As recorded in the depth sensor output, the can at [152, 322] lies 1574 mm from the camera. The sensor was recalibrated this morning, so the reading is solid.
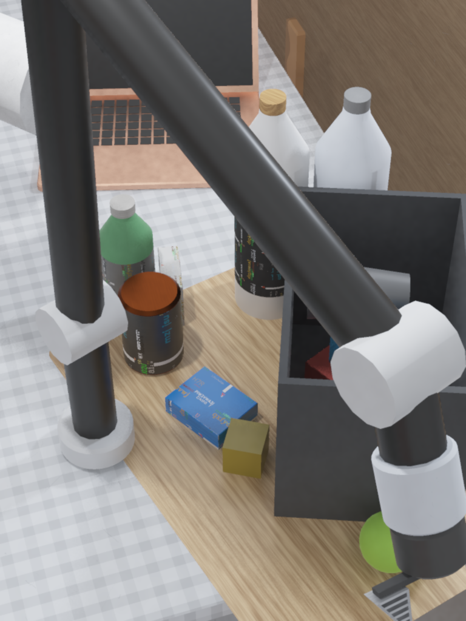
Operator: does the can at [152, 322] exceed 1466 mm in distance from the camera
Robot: Yes.
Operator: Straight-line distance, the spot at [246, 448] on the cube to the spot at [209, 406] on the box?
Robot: 97 mm.
